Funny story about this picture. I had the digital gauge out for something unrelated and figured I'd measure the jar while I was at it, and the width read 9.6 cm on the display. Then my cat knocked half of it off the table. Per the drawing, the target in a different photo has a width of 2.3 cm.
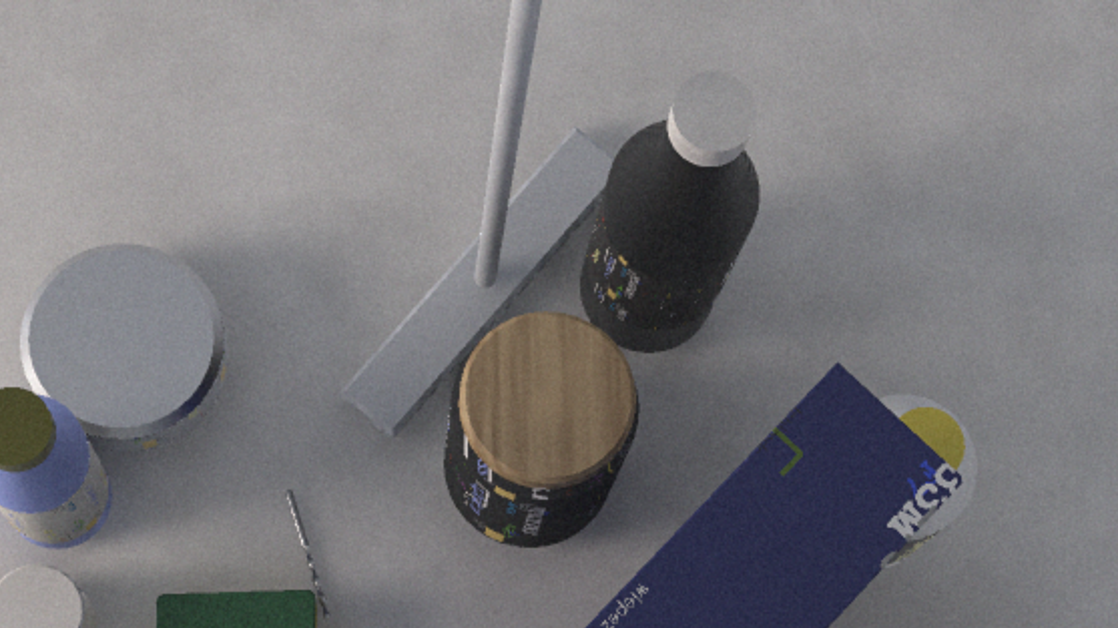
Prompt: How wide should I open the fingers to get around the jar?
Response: 9.6 cm

